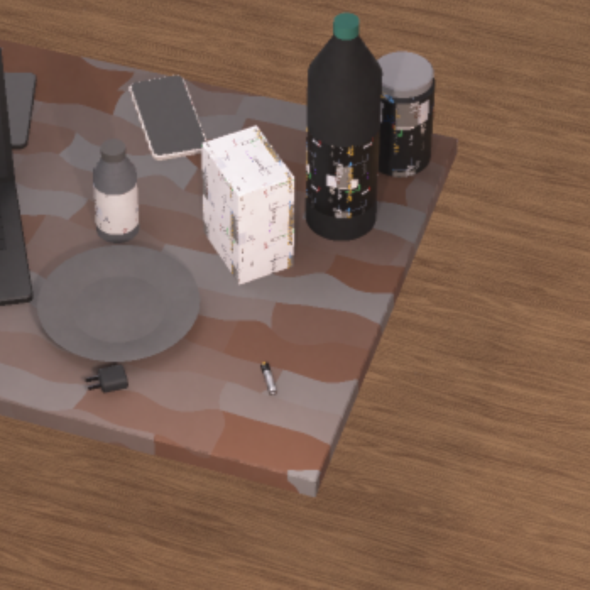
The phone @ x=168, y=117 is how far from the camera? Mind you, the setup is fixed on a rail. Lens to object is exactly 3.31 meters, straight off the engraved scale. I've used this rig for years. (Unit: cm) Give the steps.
Distance from the camera ≈ 331.0 cm (your figure)
So the depth is 331.0 cm.
